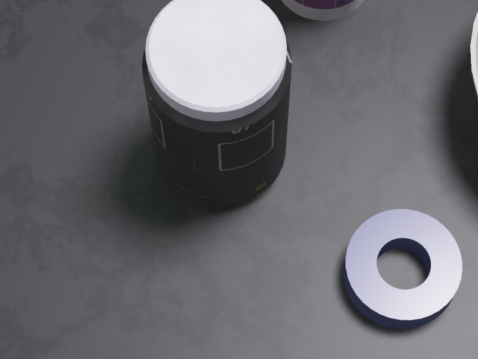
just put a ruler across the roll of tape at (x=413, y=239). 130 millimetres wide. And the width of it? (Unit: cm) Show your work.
True span = 13.0 cm (your figure)
No estimate is needed, so the answer is 13.0 cm.
